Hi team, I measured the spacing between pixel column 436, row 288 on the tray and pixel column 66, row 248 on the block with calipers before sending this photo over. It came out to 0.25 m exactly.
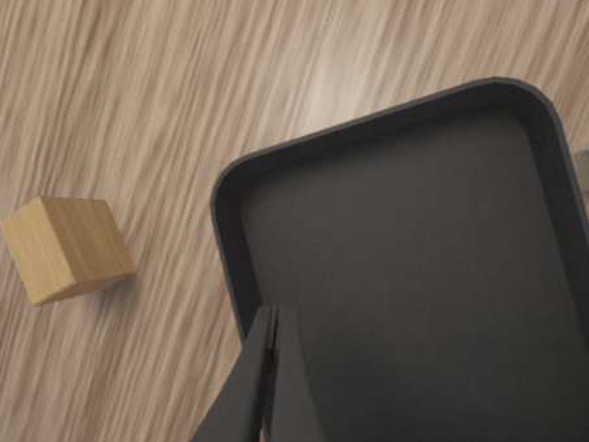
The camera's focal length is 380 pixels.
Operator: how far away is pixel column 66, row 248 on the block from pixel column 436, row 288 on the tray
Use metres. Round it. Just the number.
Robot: 0.25
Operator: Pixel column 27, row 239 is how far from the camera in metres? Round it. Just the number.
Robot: 0.27
